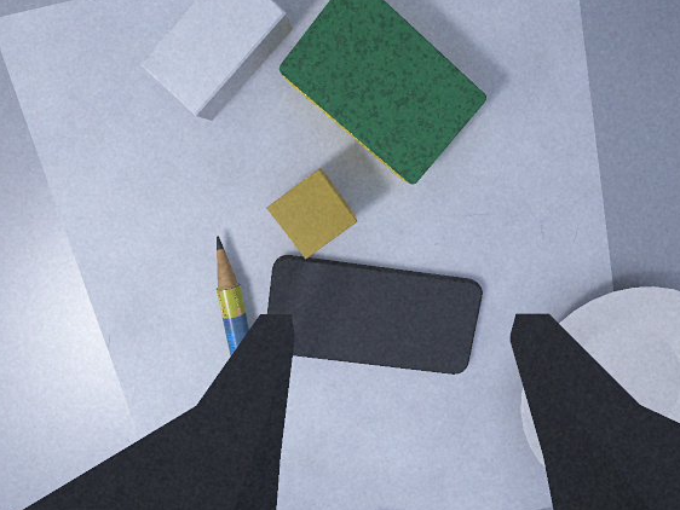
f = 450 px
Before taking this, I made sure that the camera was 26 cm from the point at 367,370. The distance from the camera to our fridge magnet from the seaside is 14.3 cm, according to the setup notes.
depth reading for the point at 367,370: 26 cm
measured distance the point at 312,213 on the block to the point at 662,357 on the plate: 21.9 cm
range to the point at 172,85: 20 cm
